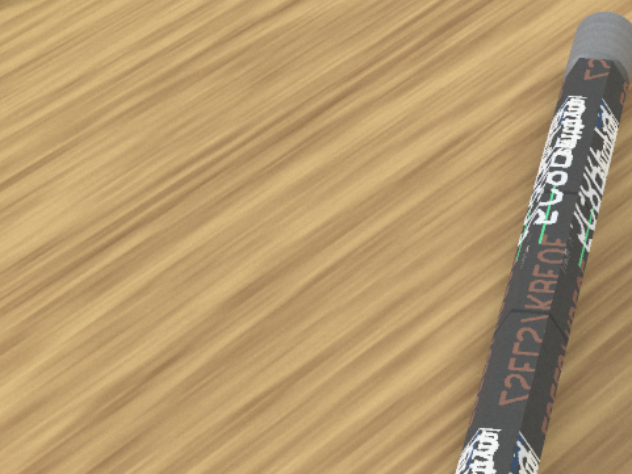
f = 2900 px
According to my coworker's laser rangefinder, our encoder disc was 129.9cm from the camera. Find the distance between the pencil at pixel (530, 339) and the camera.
36.9cm.
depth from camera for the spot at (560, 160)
40.6cm.
